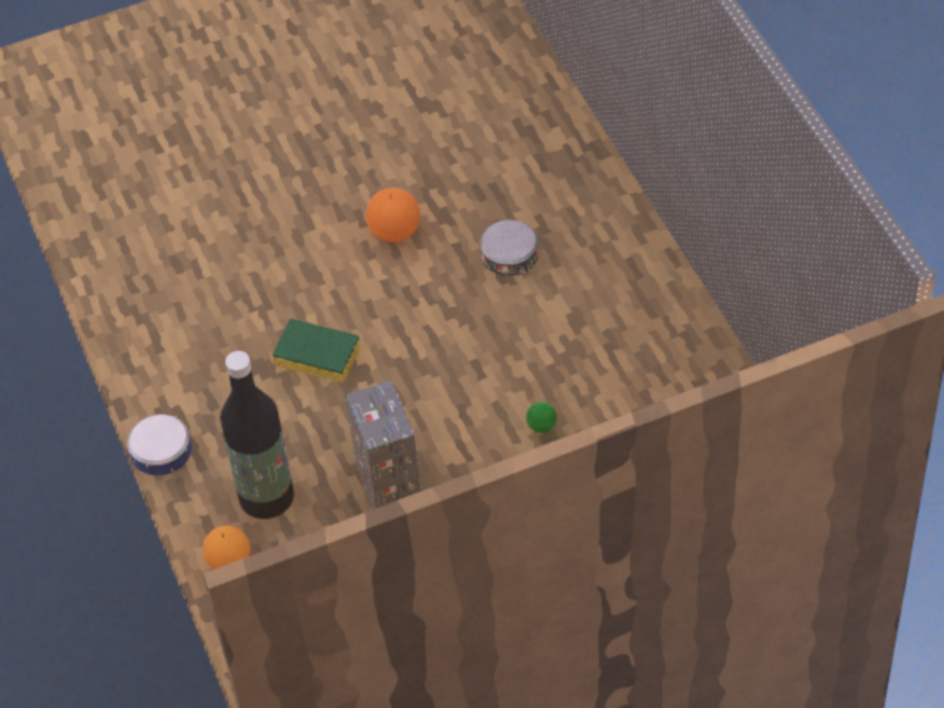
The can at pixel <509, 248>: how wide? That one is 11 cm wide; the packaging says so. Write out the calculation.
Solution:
Real span = 11.0 cm (as stated)
So the width is 11.0 cm.
